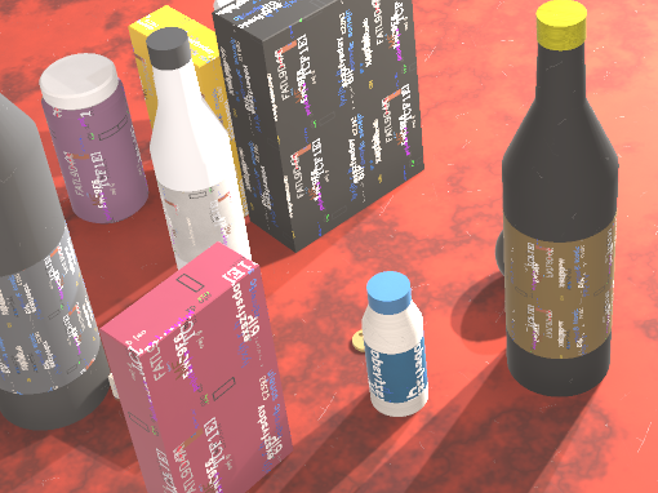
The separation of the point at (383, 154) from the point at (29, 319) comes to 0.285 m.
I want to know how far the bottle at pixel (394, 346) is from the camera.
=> 0.789 m
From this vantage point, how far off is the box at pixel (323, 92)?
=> 0.89 m
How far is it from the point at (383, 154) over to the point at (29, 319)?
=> 0.285 m
